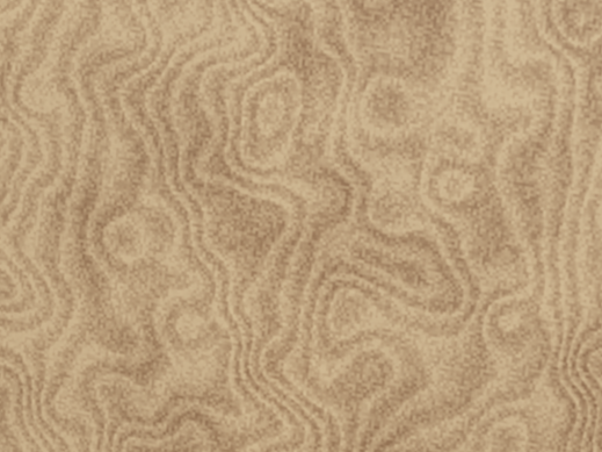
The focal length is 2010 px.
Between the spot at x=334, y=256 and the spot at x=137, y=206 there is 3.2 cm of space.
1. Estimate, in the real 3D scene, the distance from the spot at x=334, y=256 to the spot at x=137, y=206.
3.2 cm
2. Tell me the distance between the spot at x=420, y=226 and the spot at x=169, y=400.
4.9 cm
